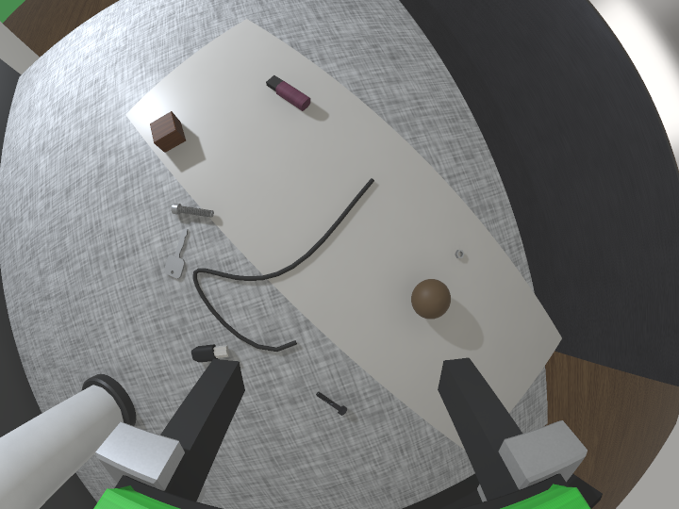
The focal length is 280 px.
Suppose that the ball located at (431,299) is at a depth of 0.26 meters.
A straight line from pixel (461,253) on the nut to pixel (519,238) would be 0.101 meters long.
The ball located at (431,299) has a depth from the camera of 0.26 meters.
